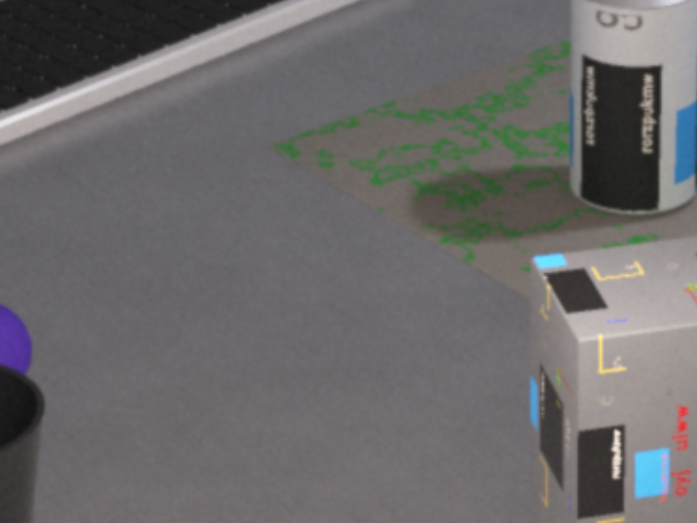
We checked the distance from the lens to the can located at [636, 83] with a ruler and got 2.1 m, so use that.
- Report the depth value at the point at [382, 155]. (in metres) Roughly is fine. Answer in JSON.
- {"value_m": 2.2}
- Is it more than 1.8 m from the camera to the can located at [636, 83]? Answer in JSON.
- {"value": true}
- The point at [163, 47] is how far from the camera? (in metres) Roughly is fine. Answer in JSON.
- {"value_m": 2.3}
